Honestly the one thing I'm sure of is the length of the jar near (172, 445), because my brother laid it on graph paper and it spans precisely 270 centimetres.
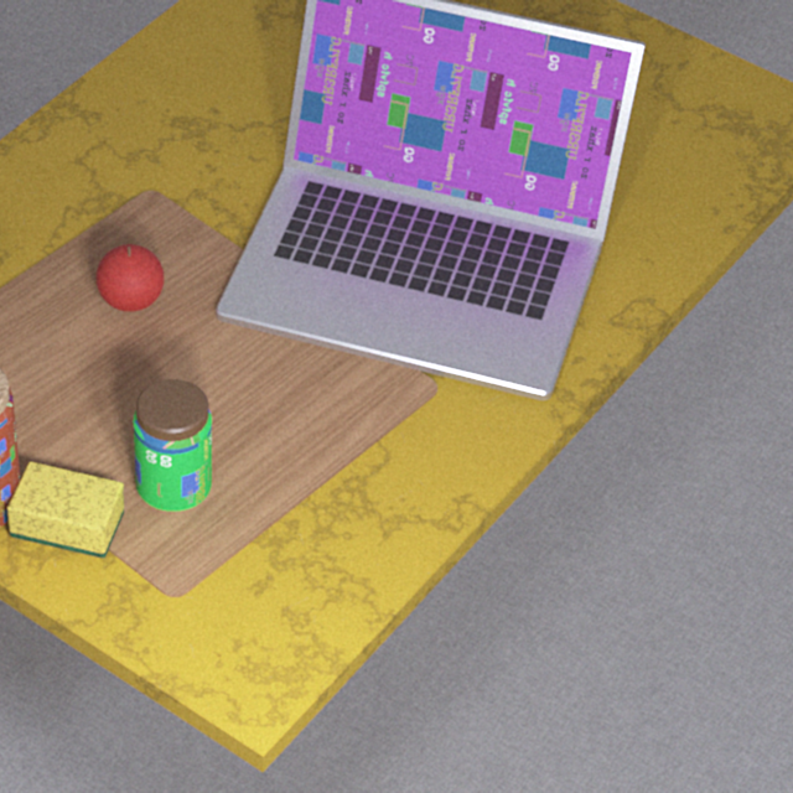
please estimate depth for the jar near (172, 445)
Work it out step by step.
270 centimetres can't be right, so I'll go by the picture.
True size ≈ 11.8 cm
Opposite edges: (172, 379), (172, 511)
Size in pixels = 511 - 379 = 132 px
Focal length ≈ 2460 px
Distance from the camera = focal length · true size / size in pixels = 2460 · 11.8 / 132 = 219.9 cm
